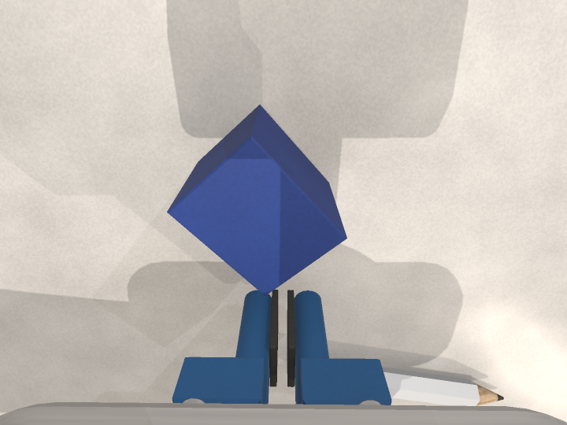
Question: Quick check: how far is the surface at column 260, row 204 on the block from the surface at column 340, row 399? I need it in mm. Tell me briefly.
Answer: Around 46 millimeters.

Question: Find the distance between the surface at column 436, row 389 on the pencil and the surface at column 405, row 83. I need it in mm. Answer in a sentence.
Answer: They're about 118 millimeters apart.

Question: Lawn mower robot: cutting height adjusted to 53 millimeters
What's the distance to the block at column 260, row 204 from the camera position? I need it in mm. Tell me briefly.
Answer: Looks like 73 millimeters.

